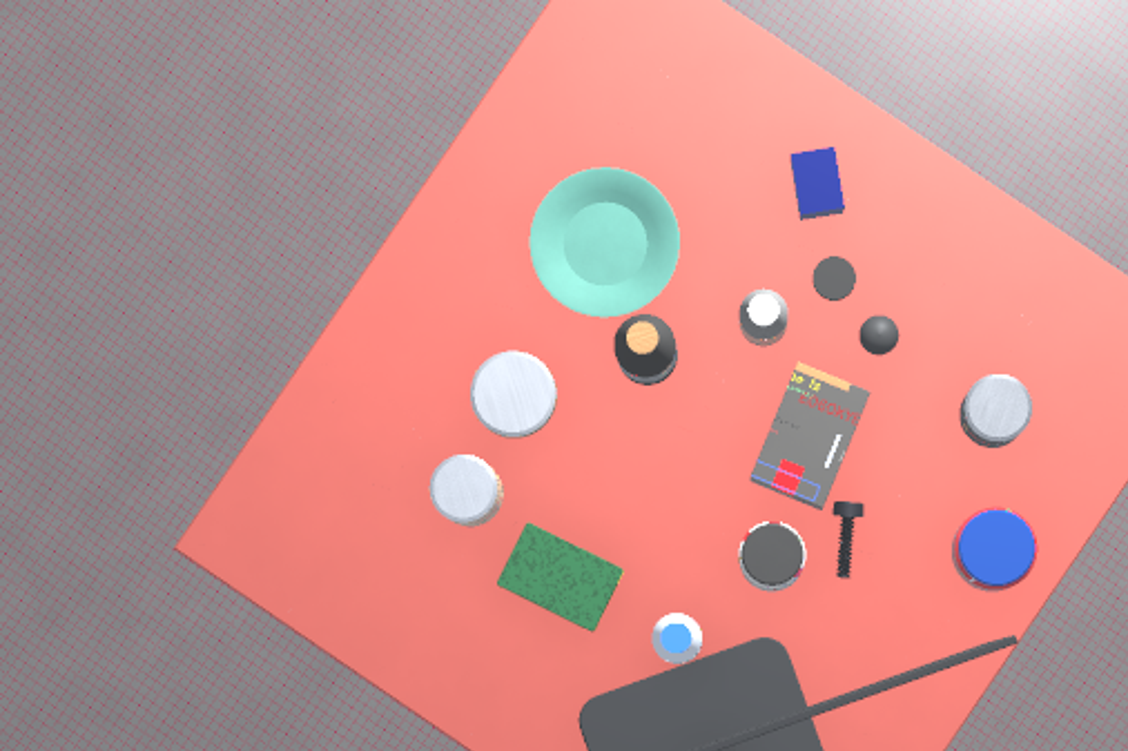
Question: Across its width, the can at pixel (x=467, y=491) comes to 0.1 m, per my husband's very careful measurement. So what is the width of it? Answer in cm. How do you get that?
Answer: Physical size ≈ 10.0 cm (given)
No estimate is needed, so the answer is 10.0 cm.
